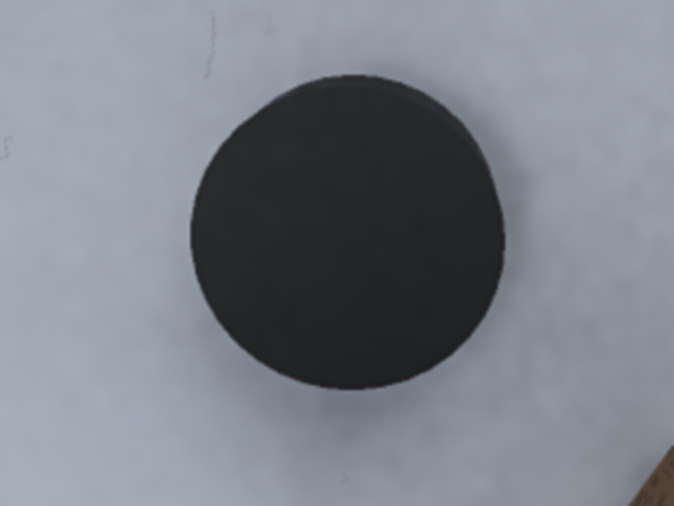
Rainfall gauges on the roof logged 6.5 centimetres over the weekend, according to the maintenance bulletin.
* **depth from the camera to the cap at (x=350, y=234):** 16.2 centimetres
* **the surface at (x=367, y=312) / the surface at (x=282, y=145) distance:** 3.2 centimetres
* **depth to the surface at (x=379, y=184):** 15.9 centimetres
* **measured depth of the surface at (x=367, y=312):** 16.5 centimetres
